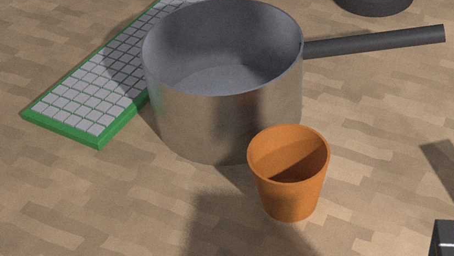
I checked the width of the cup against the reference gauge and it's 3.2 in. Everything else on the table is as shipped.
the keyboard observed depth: 33.7 in.
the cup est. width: 3.2 in.
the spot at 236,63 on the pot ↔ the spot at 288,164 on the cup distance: 8.7 in.
